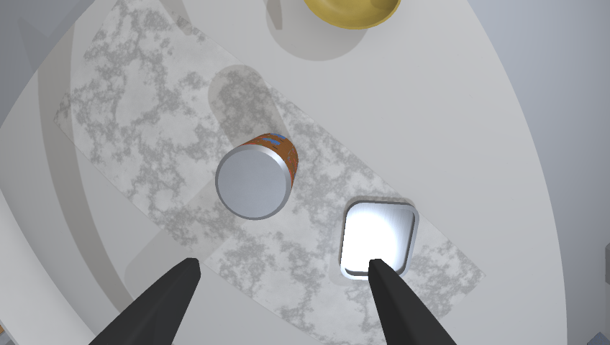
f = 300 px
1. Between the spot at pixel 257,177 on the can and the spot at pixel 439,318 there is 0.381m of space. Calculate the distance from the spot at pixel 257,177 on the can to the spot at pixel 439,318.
0.381m
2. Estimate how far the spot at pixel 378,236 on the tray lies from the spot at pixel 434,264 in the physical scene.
0.103m
